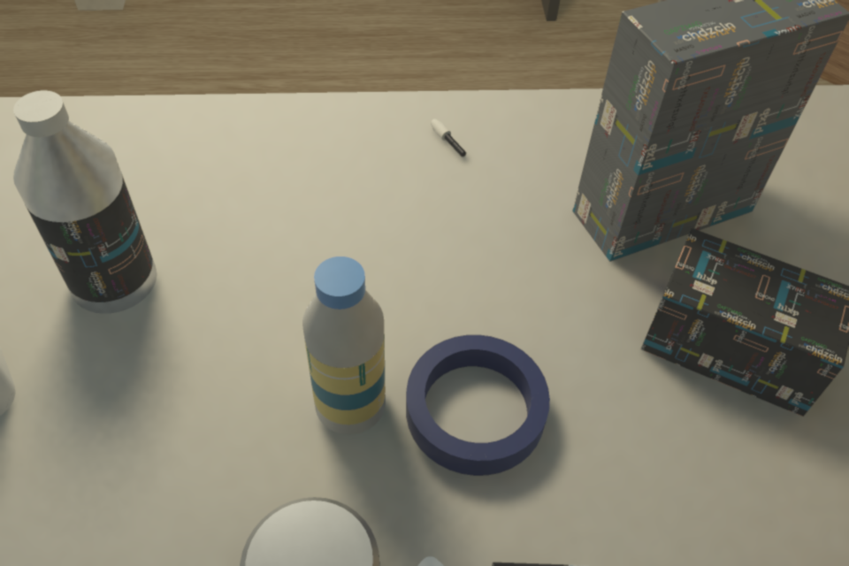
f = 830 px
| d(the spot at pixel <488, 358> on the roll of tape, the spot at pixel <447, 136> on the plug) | 249 millimeters |
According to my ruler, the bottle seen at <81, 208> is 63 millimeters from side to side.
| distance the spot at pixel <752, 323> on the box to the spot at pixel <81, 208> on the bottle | 446 millimeters |
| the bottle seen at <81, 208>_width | 63 millimeters |
